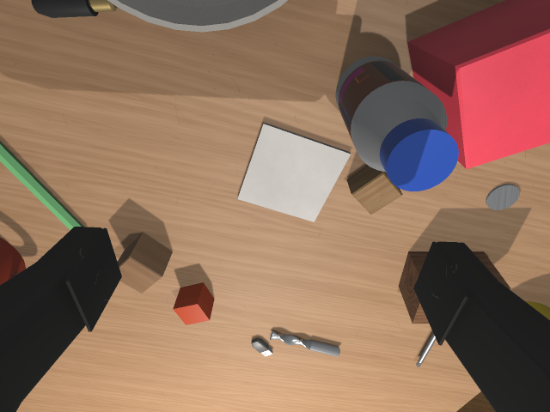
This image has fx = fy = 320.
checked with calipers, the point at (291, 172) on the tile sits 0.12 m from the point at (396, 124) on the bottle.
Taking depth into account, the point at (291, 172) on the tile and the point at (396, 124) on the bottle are 0.12 m apart.
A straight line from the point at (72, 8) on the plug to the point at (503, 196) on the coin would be 0.329 m long.
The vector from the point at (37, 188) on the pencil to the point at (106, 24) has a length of 0.146 m.
